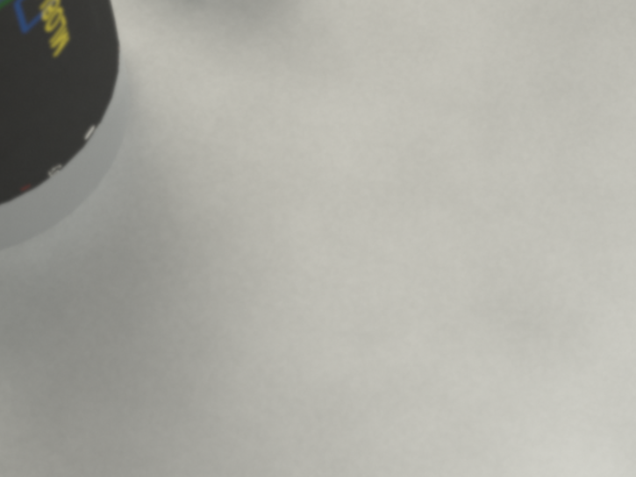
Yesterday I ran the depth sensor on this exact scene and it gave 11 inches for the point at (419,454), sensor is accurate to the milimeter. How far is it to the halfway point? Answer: Going by the figure you gave, it's 5.5 inches.
